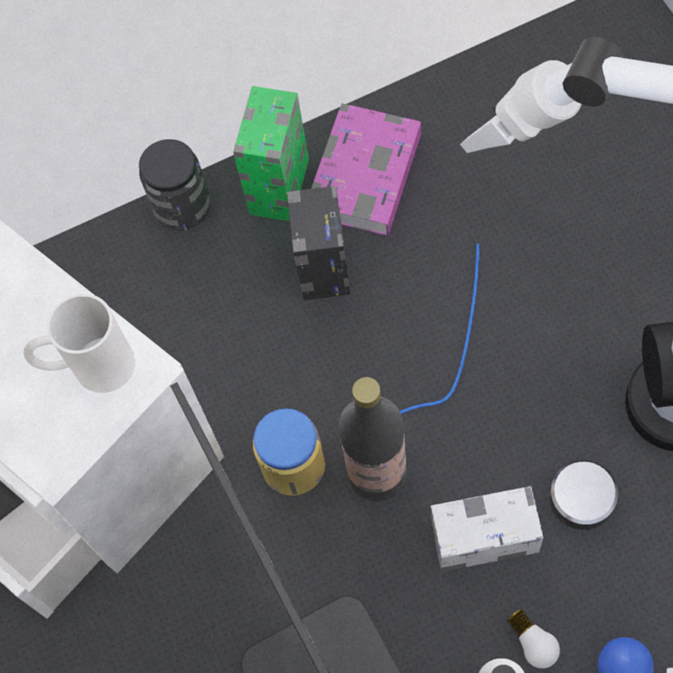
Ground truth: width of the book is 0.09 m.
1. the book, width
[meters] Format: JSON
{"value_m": 0.09}
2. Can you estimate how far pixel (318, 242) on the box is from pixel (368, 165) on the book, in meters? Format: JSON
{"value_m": 0.16}
